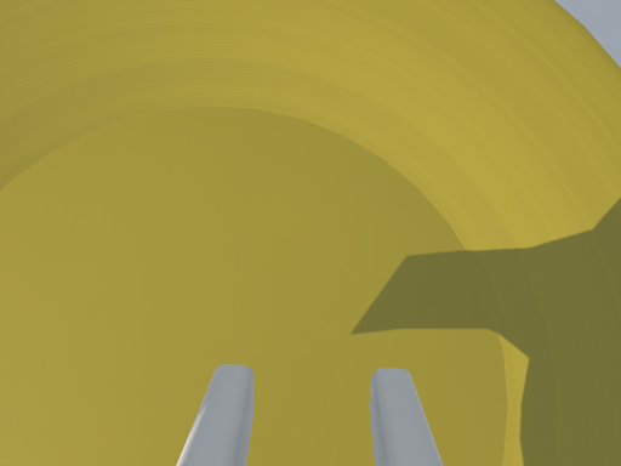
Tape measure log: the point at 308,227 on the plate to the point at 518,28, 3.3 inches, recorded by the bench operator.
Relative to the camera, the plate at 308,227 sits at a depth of 6.2 inches.
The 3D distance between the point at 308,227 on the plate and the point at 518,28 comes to 3.3 inches.
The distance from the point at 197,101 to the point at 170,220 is 1.4 inches.
